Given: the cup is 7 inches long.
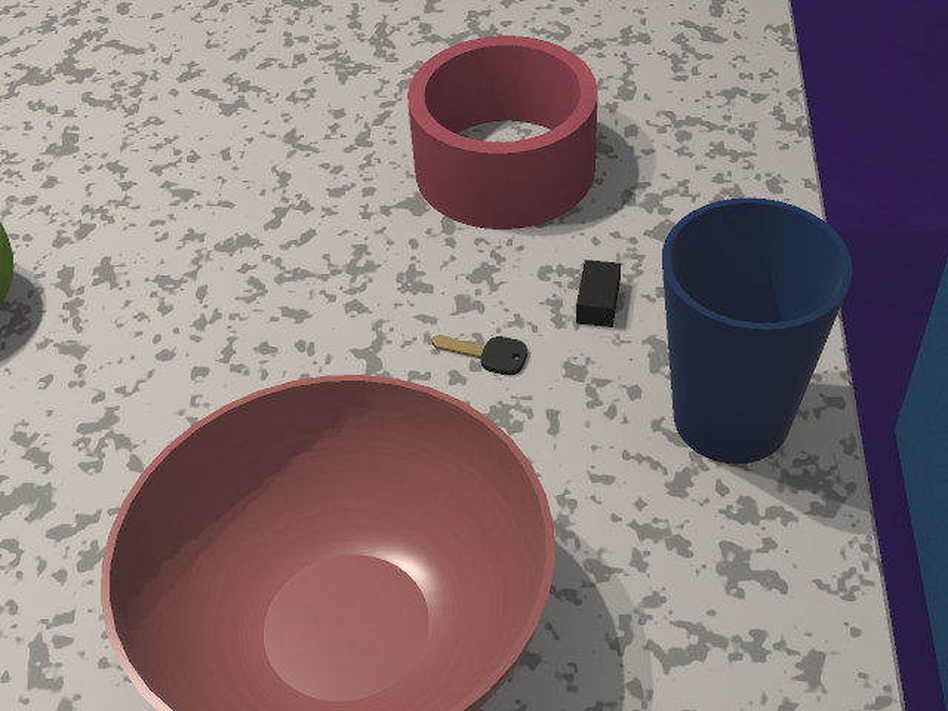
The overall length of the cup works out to 7 inches.
